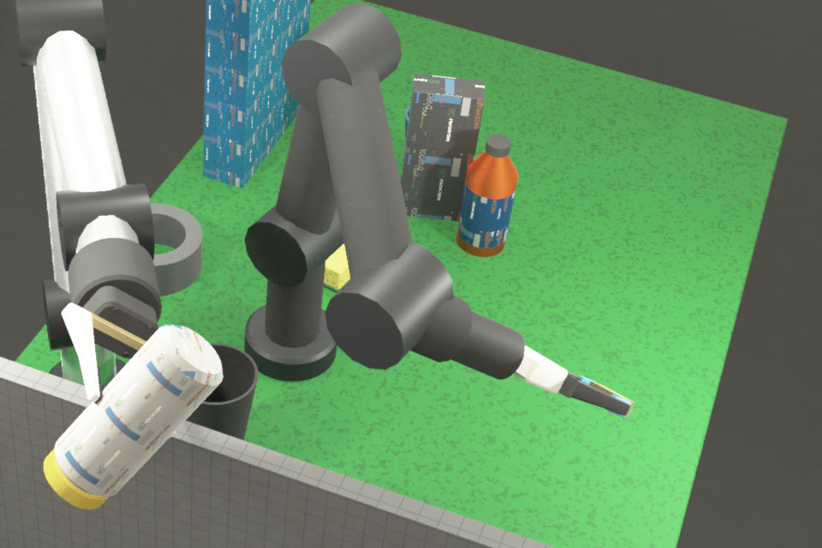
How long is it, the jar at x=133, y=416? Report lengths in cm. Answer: 16.2 cm.
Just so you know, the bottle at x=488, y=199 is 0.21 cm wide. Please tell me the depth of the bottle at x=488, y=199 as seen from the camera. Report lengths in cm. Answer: 174.5 cm.
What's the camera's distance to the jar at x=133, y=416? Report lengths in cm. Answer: 105.8 cm.
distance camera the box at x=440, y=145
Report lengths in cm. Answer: 177.4 cm.
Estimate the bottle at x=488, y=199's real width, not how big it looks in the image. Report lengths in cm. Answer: It looks closer to 6.1 cm, so I'd double-check that 0.21 cm.
